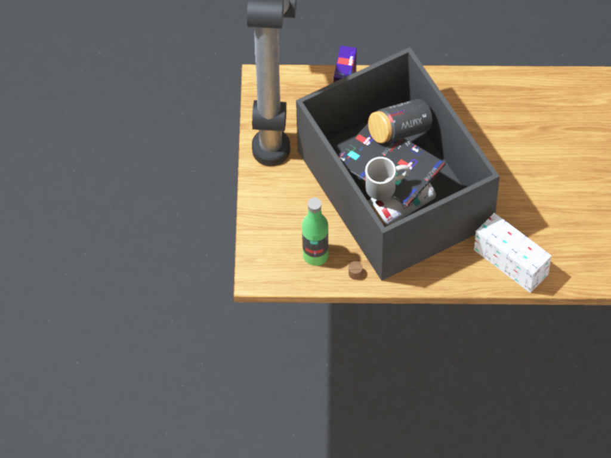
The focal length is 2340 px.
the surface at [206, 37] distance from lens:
669 centimetres
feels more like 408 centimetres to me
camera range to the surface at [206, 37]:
669 centimetres
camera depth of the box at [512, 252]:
527 centimetres
